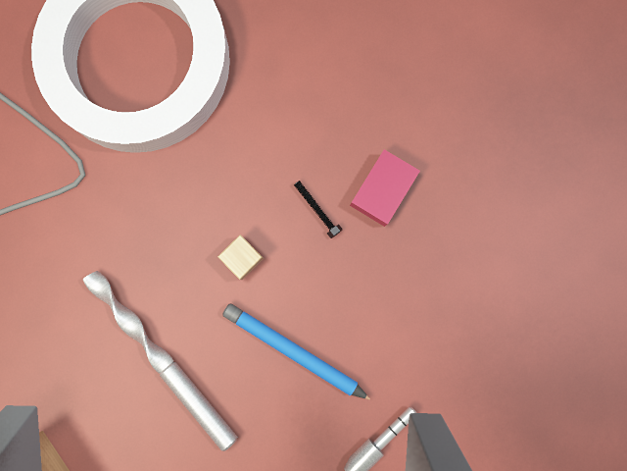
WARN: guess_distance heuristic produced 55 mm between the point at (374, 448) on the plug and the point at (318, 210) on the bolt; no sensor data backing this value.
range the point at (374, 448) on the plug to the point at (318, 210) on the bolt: 138 mm
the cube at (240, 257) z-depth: 365 mm
